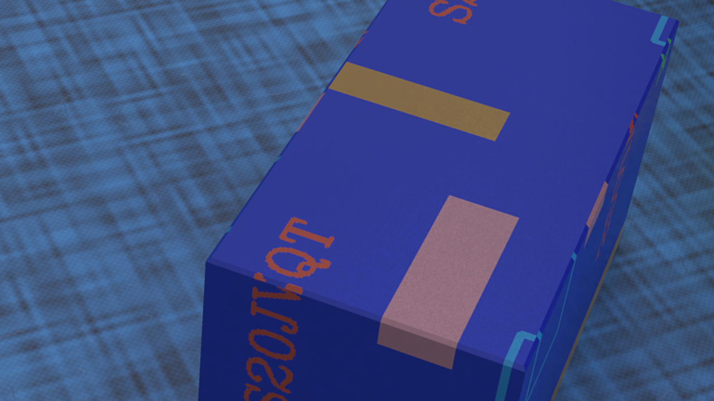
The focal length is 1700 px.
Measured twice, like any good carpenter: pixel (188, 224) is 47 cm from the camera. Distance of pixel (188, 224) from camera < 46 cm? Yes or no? no
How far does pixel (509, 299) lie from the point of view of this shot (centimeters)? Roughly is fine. roughly 35 cm
